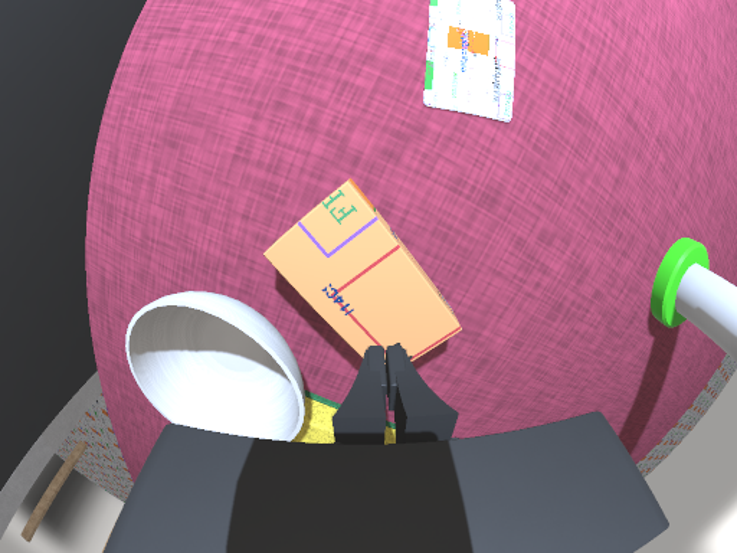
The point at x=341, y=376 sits 22 cm from the camera.
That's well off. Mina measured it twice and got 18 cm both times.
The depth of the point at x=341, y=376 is 18 cm.
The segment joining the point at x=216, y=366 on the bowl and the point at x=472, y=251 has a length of 17 cm.
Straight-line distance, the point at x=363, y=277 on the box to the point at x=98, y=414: 202 cm.
